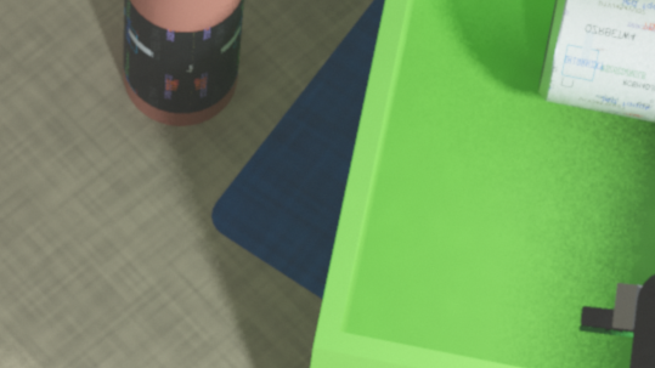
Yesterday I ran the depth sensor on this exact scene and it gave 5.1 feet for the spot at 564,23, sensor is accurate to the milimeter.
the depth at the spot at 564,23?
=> 5.1 feet.
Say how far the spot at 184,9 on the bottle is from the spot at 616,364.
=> 0.7 feet.
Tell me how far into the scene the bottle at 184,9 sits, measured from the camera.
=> 4.9 feet.
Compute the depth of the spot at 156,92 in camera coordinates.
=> 5.1 feet.
